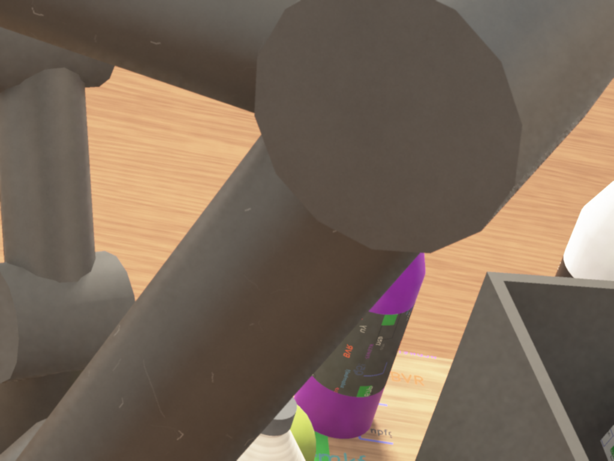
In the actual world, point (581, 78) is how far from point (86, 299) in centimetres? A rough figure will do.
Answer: Roughly 50 cm in a straight line.
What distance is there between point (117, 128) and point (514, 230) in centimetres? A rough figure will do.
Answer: It comes to 65 cm.
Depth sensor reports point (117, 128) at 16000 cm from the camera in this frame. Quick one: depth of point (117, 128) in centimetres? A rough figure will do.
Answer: That 16000 cm doesn't fit this picture. I'd estimate 295 cm.
